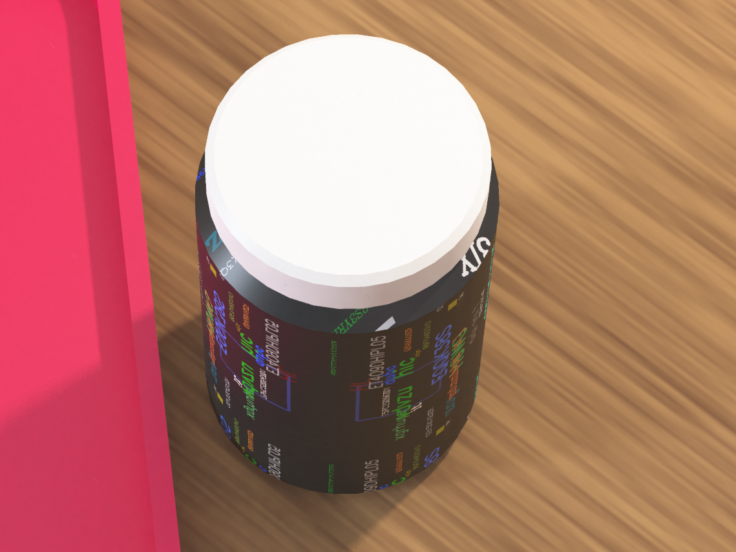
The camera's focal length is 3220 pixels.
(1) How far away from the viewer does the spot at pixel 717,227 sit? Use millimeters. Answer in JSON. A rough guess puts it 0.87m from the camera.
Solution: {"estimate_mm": 844}
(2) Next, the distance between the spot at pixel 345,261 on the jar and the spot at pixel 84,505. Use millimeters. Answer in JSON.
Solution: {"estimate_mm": 134}
